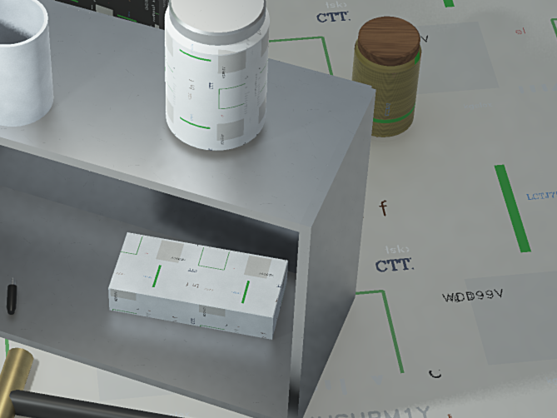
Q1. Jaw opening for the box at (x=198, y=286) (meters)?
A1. approx. 0.08 m

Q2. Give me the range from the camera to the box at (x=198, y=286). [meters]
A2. approx. 1.9 m

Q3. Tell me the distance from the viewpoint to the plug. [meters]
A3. approx. 1.92 m

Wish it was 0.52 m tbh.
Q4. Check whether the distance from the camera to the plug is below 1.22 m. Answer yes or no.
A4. no

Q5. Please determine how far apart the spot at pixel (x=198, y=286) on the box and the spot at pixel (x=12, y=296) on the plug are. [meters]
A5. approx. 0.19 m

